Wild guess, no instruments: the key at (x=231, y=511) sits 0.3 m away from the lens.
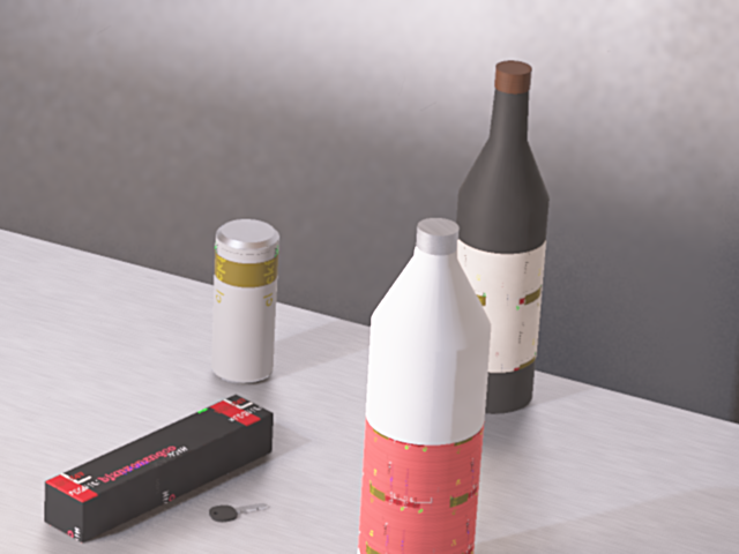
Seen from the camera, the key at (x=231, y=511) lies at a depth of 2.6 m.
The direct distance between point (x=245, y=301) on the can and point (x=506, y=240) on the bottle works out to 0.2 m.
